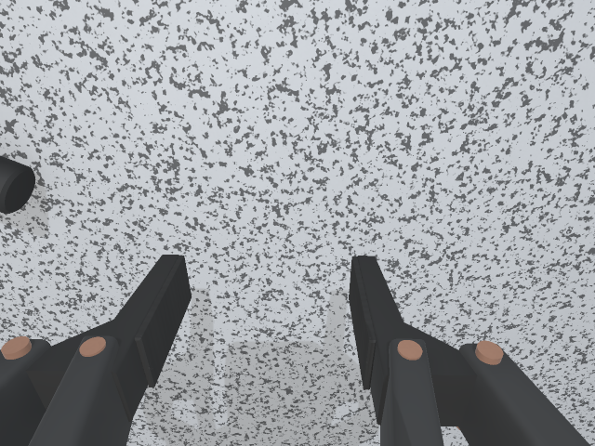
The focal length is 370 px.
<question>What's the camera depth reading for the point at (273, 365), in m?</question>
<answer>0.166 m.</answer>
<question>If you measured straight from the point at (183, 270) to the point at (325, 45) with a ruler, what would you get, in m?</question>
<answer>0.076 m.</answer>
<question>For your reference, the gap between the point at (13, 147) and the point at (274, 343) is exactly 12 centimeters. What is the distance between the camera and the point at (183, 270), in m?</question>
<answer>0.104 m.</answer>
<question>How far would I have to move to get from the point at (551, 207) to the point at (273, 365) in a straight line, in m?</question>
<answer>0.128 m.</answer>
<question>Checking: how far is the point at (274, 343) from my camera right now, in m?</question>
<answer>0.16 m.</answer>
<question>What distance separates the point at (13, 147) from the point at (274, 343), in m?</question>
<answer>0.12 m.</answer>
